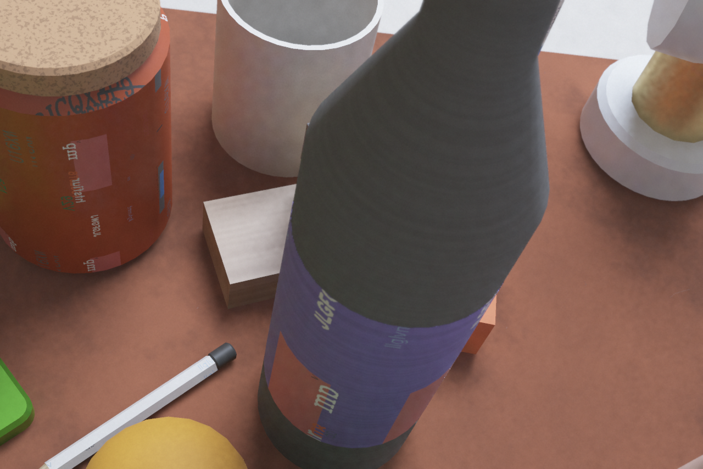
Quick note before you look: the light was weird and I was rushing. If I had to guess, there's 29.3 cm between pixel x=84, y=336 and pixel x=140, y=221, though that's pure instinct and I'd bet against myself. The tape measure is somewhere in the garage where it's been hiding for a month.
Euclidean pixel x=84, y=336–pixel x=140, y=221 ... 6.1 cm
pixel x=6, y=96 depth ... 32.1 cm
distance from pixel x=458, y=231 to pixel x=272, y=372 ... 14.7 cm
